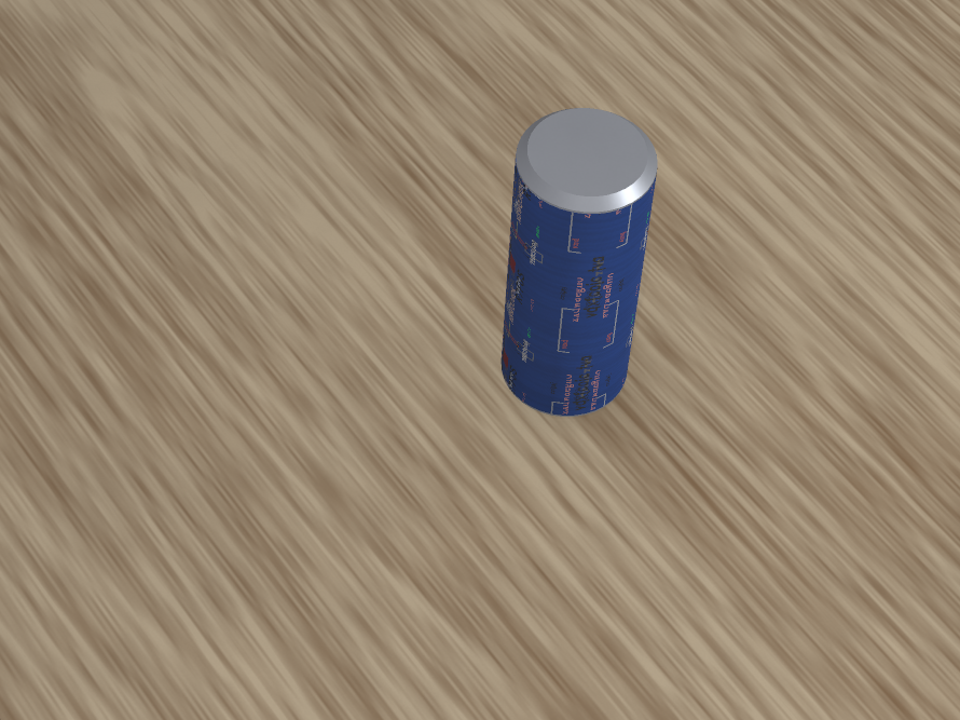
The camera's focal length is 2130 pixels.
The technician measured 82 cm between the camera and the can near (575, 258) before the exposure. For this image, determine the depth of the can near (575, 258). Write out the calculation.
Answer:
Distance from the camera ≈ 82.0 cm, as given
There's nothing to calculate: the depth is 82.0 cm.
